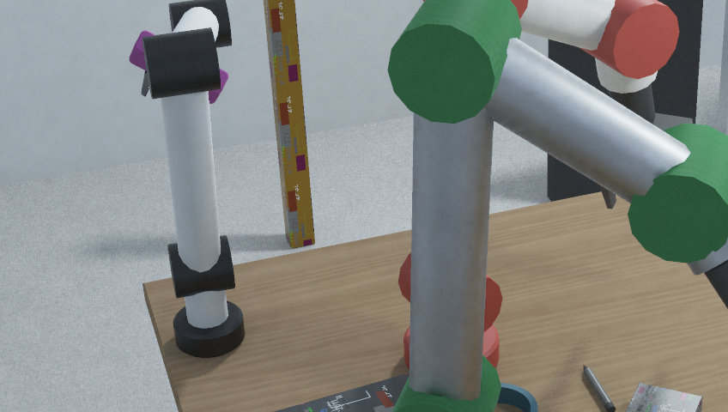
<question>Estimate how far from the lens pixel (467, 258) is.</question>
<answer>approx. 4.7 ft</answer>
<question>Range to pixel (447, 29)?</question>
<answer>approx. 4.2 ft</answer>
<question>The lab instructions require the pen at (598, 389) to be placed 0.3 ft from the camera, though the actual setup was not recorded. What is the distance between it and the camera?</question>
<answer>approx. 5.9 ft</answer>
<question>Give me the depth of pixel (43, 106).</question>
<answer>approx. 13.5 ft</answer>
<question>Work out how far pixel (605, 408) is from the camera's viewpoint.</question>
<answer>approx. 5.9 ft</answer>
